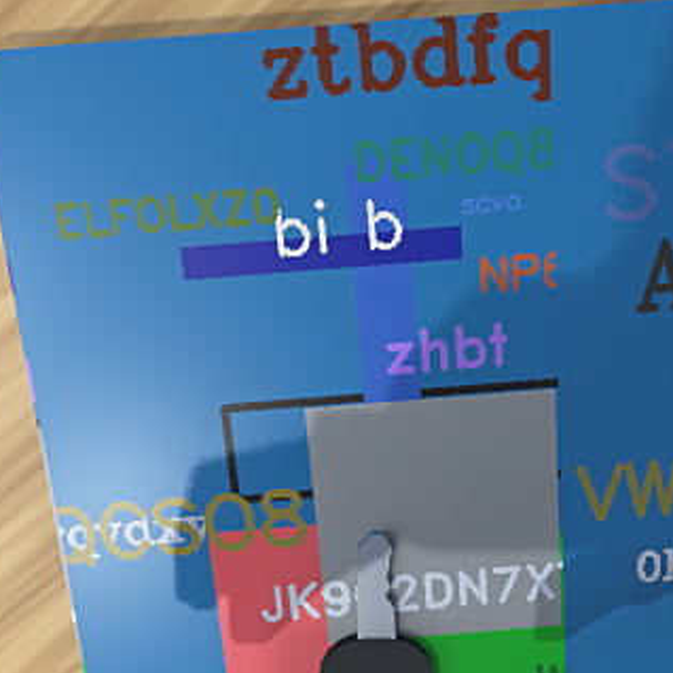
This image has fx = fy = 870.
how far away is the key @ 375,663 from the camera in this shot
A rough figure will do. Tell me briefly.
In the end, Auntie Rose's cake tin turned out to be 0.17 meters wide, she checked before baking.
The camera depth at the key @ 375,663 is 0.17 meters.
